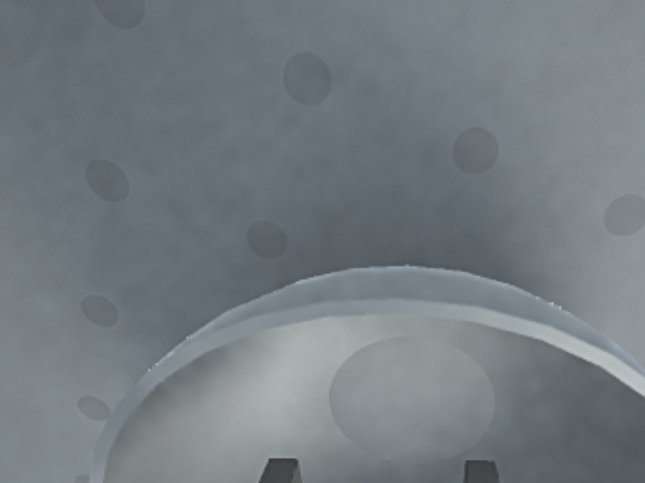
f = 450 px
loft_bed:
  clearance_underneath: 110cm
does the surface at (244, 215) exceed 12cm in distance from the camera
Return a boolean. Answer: true
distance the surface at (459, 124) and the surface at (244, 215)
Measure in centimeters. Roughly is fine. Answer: 7cm
